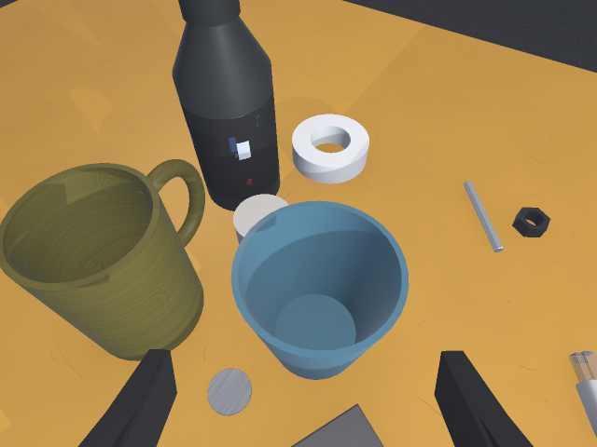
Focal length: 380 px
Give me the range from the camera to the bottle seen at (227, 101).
I'd say 21 cm.
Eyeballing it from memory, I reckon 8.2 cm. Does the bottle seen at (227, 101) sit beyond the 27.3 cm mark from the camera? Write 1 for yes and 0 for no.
0
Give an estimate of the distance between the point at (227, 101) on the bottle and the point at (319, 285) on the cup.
About 12 cm.
